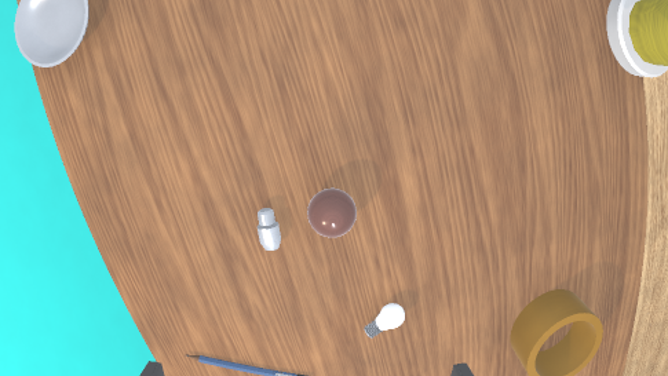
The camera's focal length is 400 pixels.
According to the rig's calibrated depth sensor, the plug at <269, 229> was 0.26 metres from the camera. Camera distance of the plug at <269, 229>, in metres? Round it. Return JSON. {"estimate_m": 0.26}
